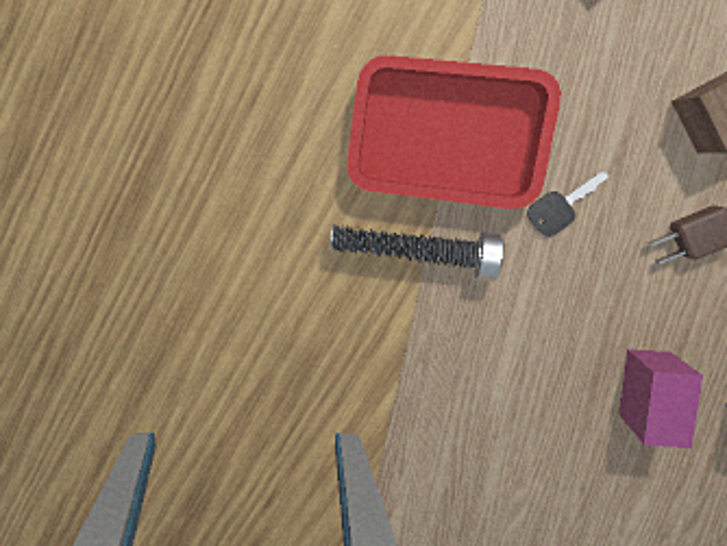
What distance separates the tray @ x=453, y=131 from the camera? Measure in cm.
about 39.6 centimeters
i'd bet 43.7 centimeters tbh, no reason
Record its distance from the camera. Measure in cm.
about 39.6 centimeters
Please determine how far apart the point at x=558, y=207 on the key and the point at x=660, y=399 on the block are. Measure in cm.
about 13.1 centimeters
